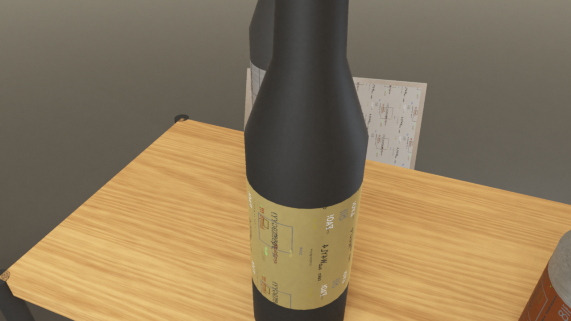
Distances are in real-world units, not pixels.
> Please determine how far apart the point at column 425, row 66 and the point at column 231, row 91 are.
about 61 centimeters
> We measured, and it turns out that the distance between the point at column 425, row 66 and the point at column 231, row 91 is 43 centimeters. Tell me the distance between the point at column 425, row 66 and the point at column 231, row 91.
43 centimeters
